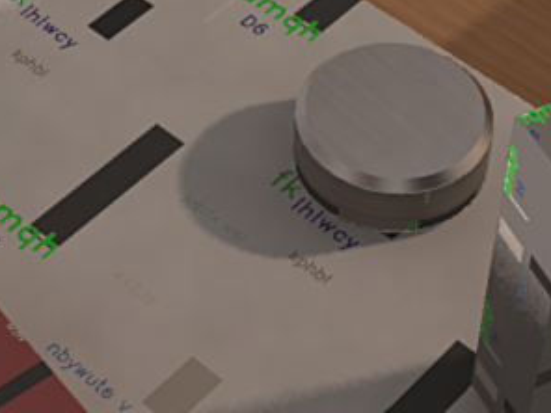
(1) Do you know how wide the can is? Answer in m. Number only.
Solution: 0.083
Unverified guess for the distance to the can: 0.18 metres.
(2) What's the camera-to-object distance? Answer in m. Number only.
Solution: 0.85
